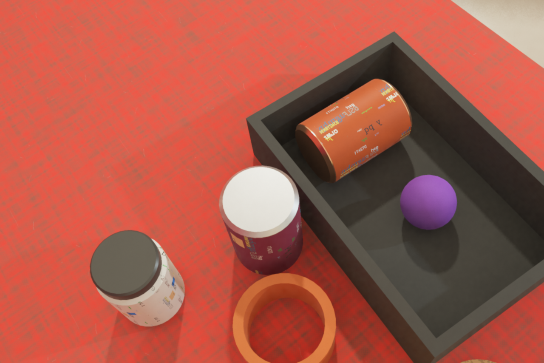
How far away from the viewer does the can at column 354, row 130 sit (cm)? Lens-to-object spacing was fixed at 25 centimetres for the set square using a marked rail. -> 59 centimetres
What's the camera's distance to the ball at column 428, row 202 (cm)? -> 56 centimetres
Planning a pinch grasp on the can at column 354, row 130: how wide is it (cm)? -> 7 centimetres
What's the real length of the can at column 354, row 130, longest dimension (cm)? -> 12 centimetres
